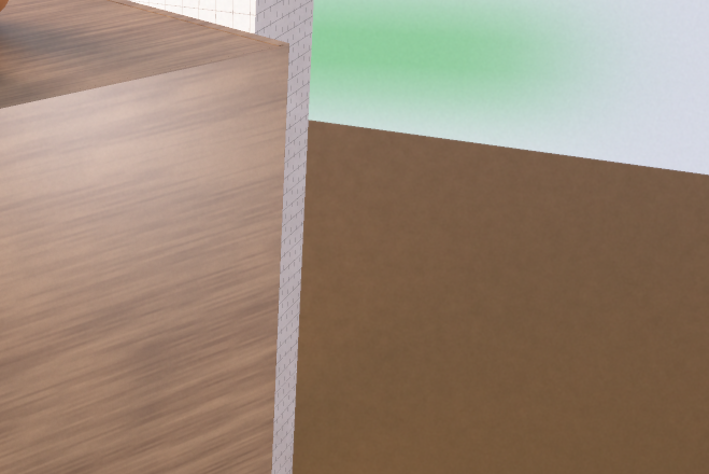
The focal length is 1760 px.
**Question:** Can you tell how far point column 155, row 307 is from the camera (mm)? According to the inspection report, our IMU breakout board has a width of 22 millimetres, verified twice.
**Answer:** 879 millimetres

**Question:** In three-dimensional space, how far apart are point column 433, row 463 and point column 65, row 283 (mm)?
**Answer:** 2696 millimetres

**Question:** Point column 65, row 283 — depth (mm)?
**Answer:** 827 millimetres

